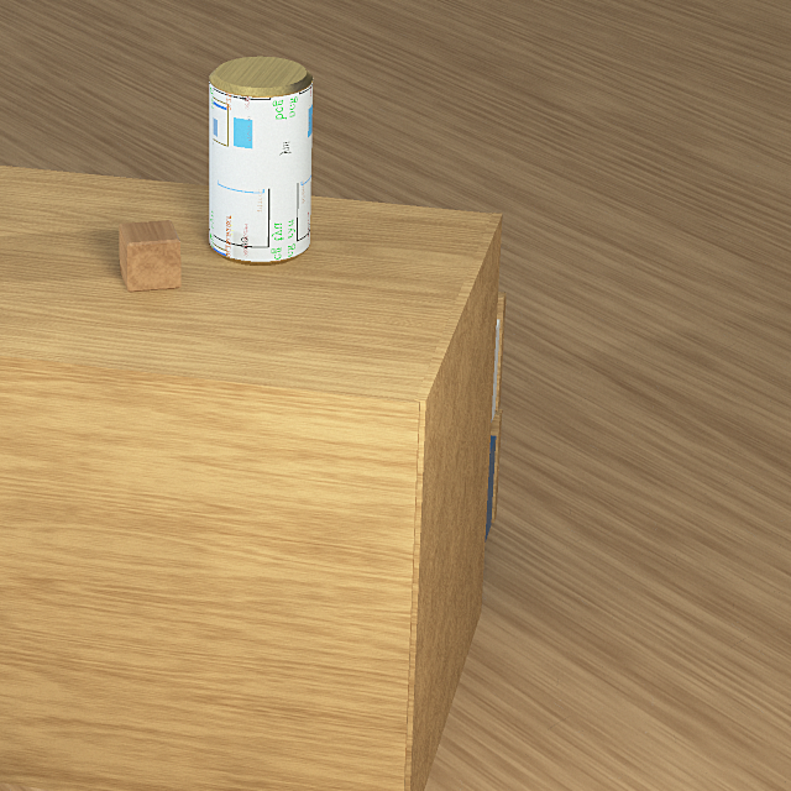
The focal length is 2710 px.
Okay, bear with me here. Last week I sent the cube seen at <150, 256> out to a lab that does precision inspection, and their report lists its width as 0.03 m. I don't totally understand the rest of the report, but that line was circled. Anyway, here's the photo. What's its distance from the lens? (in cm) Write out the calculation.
True size: about 3.0 cm (given)
Endpoints: (119, 257), (179, 254)
Size in pixels = sqrt((179 - 119)^2 + (257 - 254)^2) = 60 px
Depth = focal length * true size / size in pixels = 2710 * 3.0 / 60 = 135.5 cm
